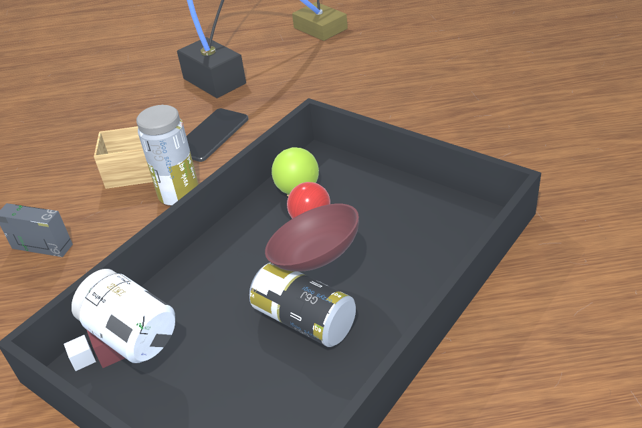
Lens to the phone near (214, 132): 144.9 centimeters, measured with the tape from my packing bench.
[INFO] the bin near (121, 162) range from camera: 132.2 centimeters
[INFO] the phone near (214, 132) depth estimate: 144.9 centimeters
